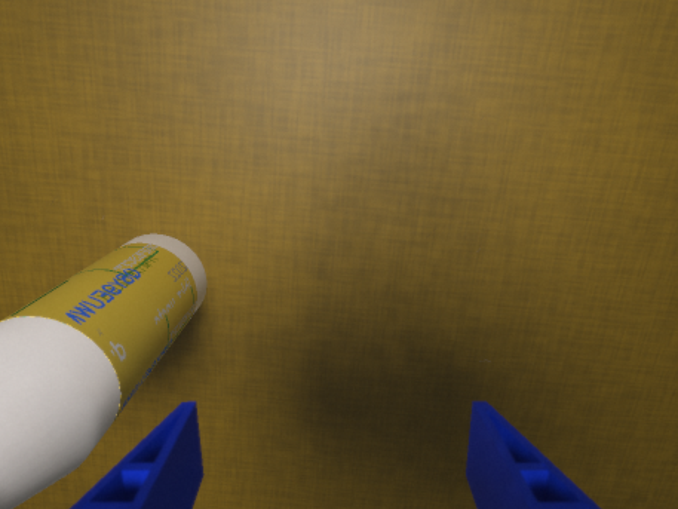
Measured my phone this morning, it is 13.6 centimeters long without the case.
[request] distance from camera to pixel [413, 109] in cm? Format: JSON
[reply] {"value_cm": 19.7}
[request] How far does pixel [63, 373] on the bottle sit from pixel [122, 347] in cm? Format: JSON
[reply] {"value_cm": 2.4}
